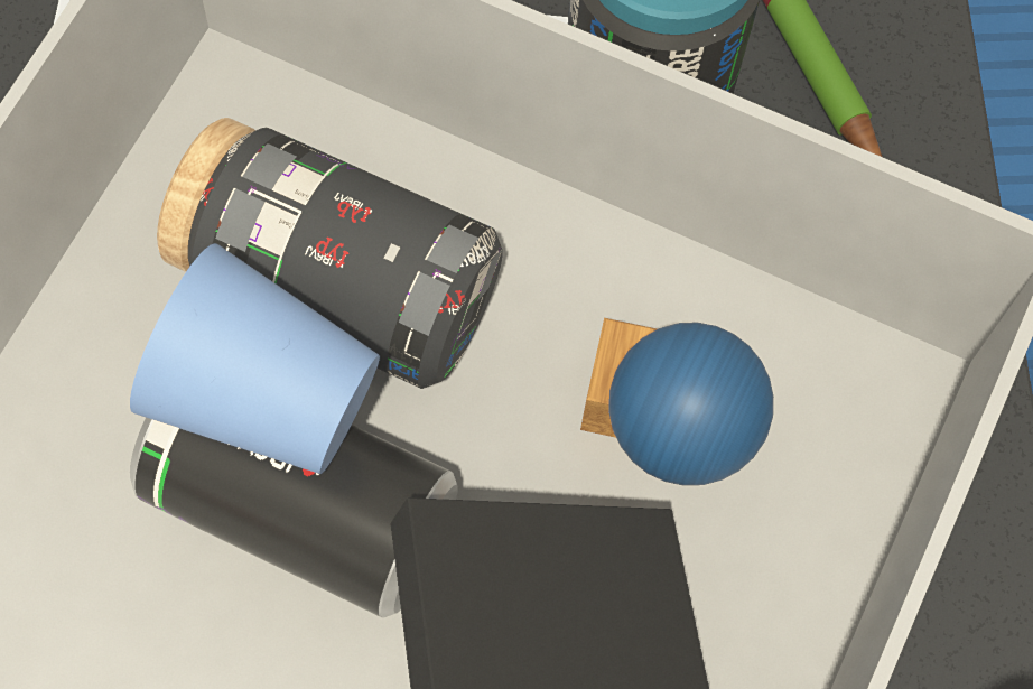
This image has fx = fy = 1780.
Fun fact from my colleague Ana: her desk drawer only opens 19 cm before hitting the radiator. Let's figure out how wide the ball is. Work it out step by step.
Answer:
Depth ≈ 69.5 cm
Endpoints: (610, 404), (773, 404)
Span in pixels = 773 − 610 = 163 px
Actual span = depth × span in pixels ÷ focal length = 69.5 × 163 ÷ 1780 = 6.4 cm
